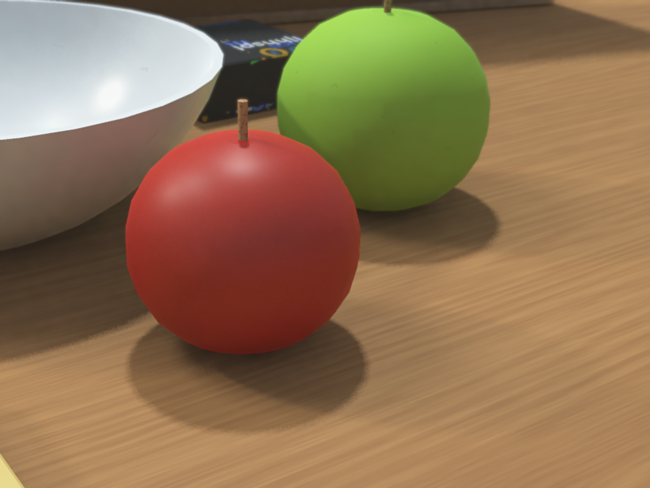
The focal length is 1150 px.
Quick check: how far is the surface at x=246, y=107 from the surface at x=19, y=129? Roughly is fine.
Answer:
The straight-line distance between the surface at x=246, y=107 and the surface at x=19, y=129 is 18 cm.
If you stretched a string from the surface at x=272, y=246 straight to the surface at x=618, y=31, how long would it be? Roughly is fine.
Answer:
The straight-line distance between the surface at x=272, y=246 and the surface at x=618, y=31 is 44 cm.
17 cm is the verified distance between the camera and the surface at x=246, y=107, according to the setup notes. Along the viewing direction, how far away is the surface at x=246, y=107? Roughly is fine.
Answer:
Measured from the camera, the surface at x=246, y=107 is 17 cm away.
